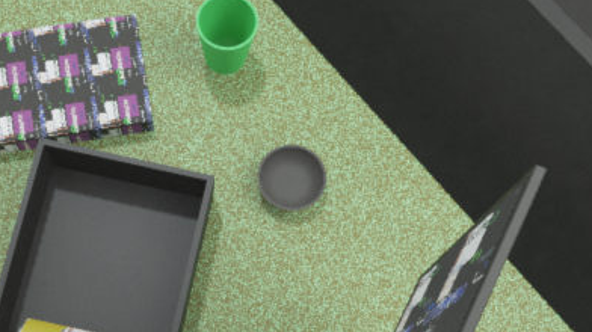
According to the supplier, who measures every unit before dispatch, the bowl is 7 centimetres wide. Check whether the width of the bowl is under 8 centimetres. yes
